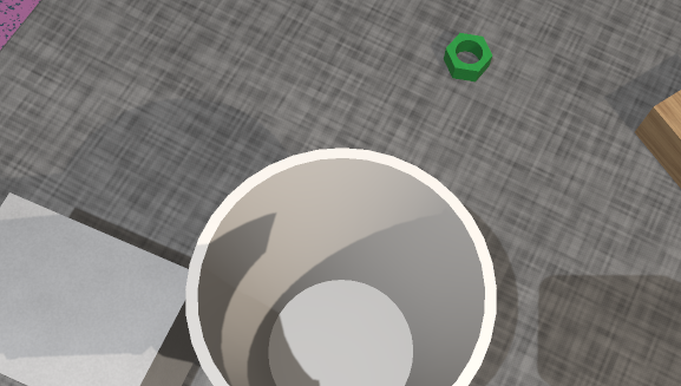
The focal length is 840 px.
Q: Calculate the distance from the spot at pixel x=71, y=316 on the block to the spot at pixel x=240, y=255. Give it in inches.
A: Approximately 2.1 inches.
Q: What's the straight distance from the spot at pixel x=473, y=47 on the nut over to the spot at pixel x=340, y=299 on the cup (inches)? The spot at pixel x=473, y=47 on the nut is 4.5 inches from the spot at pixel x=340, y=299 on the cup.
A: I get 4.5 inches.
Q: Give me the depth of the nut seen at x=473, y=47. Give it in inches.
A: 12.9 inches.
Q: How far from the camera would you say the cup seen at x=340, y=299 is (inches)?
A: 11.4 inches from the camera.
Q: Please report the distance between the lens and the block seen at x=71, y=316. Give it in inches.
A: That's 9.6 inches.
